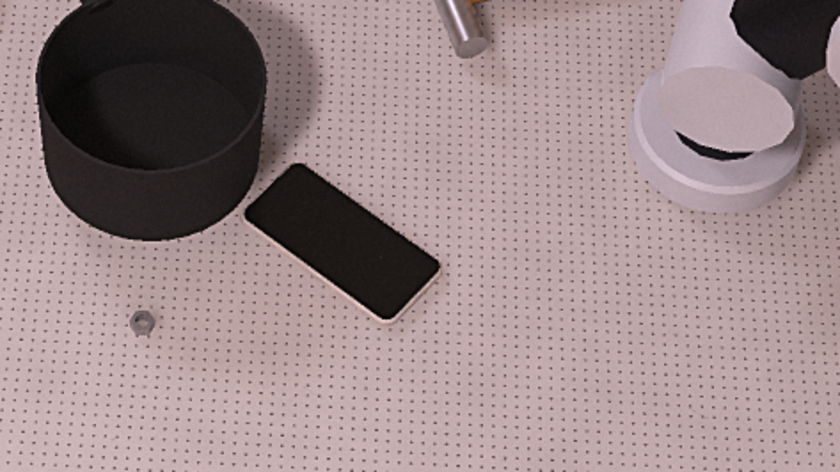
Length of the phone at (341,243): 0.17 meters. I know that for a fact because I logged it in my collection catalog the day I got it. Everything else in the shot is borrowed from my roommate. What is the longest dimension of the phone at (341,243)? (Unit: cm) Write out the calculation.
Physical span = 17.0 cm (as stated)
Answer: 17.0 cm
